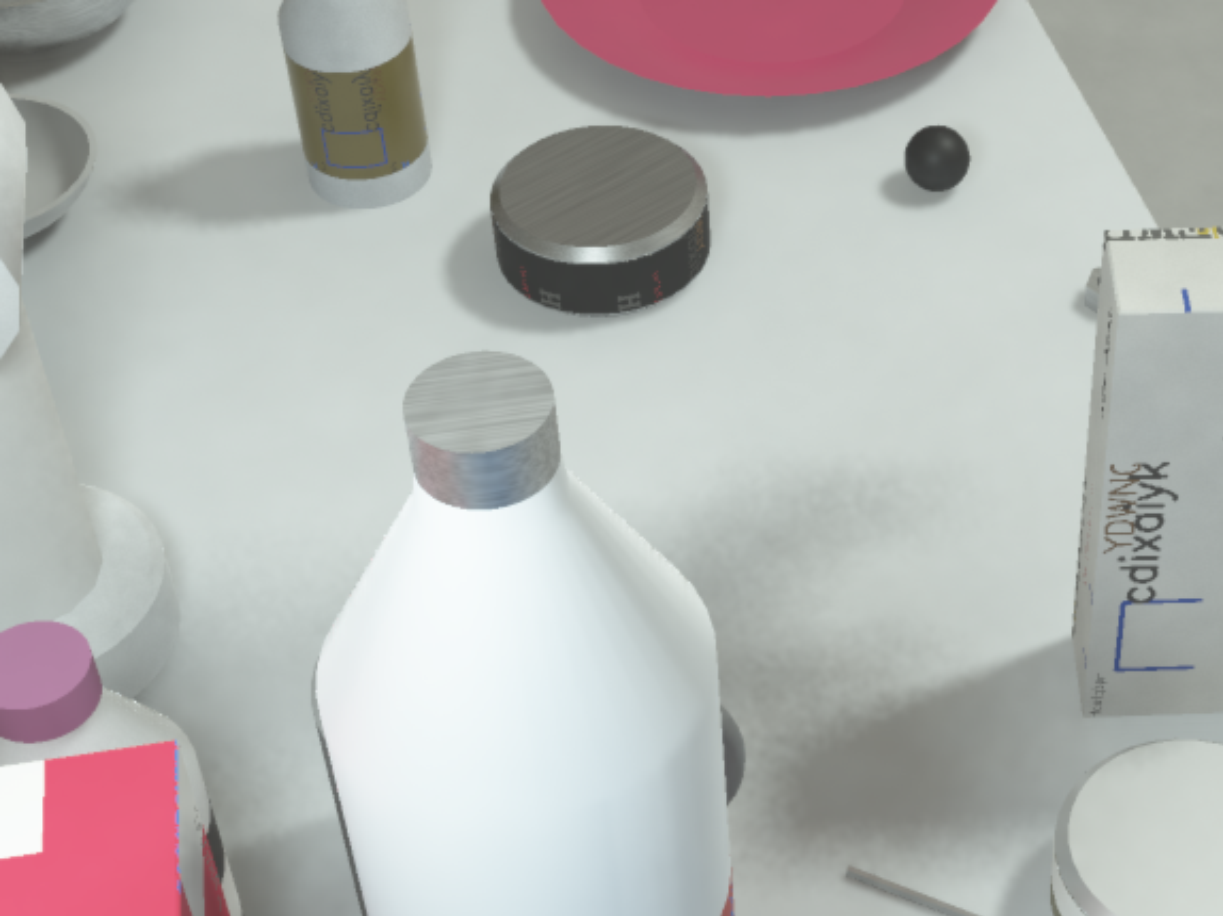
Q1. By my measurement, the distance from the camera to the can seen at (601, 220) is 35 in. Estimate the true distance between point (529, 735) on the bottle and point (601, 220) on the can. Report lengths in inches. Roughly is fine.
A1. 17 in.

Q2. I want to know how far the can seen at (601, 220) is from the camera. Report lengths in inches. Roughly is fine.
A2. 35 in.

